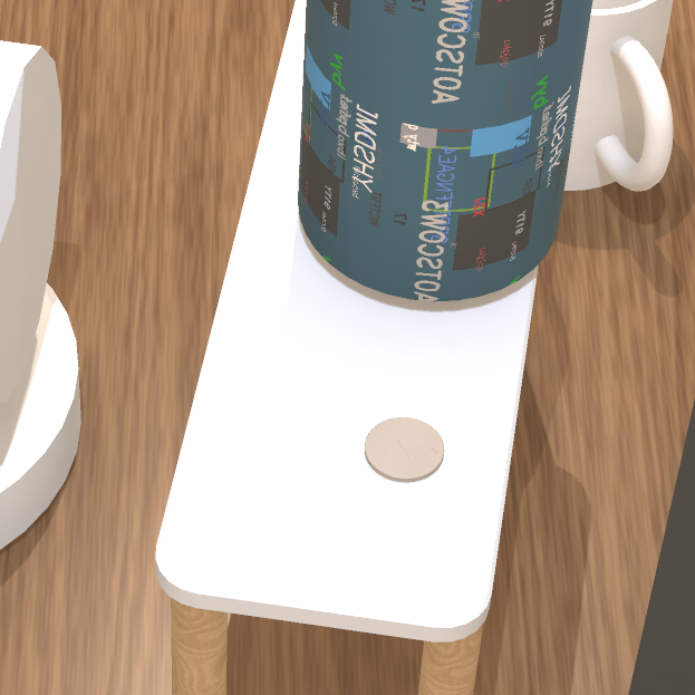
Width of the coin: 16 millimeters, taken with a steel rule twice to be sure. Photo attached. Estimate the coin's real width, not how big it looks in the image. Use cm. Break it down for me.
Actual span = 1.6 cm (as stated)
So the width is 1.6 cm.
